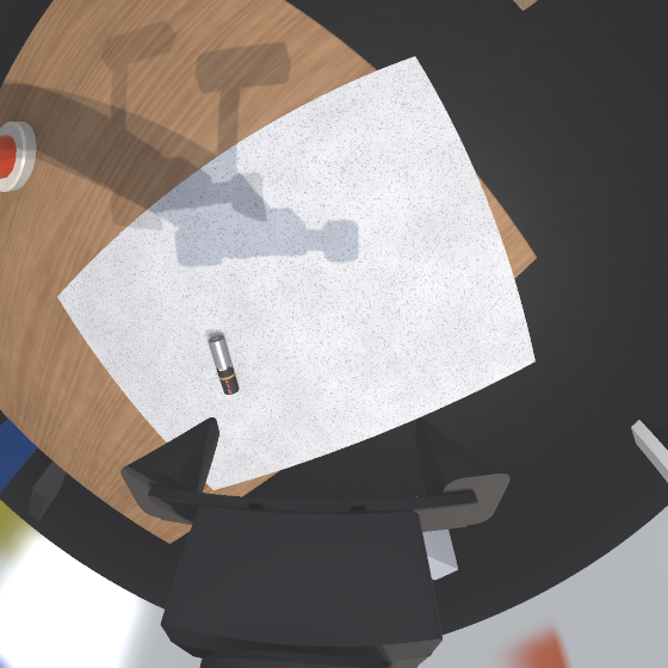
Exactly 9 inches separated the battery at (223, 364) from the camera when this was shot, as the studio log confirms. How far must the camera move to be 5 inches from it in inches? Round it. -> 4
